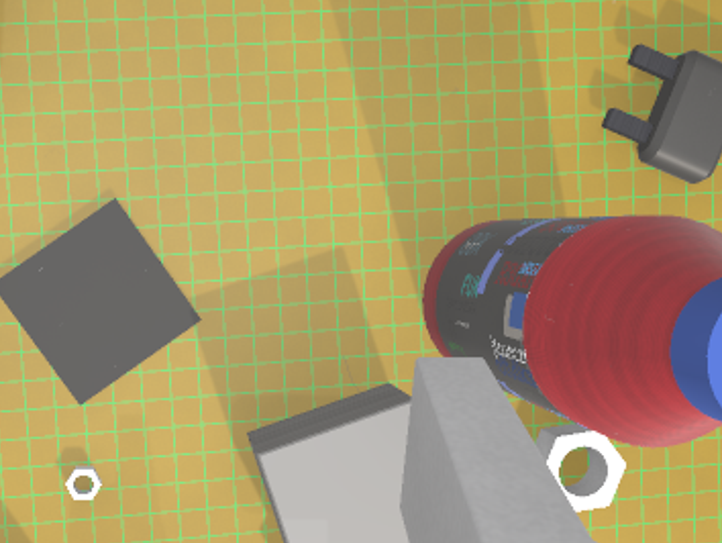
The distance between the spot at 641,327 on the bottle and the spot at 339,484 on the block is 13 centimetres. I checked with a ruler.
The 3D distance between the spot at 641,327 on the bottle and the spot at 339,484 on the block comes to 13 centimetres.
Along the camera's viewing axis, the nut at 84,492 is 35 centimetres out.
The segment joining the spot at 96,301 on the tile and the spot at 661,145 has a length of 21 centimetres.
